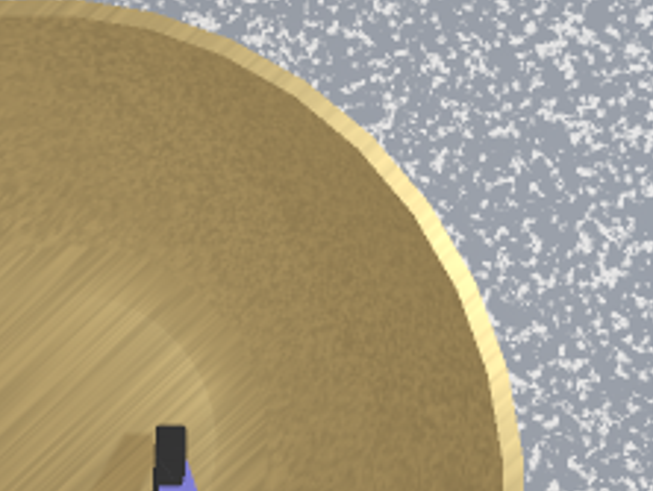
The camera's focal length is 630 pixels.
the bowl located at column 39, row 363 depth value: 12.8 cm
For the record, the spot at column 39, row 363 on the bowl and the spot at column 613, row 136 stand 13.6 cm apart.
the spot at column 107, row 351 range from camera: 13 cm
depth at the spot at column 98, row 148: 12.3 cm
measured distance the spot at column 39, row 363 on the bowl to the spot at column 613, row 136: 13.6 cm
